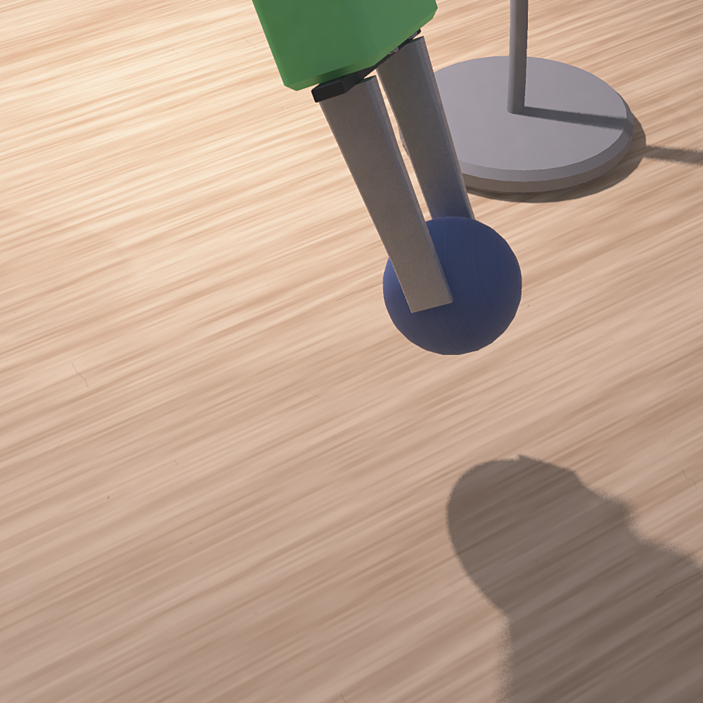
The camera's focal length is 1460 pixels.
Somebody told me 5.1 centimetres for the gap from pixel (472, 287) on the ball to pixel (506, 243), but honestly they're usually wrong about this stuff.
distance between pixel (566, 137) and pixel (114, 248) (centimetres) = 29.3
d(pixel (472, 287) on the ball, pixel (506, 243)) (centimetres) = 3.7
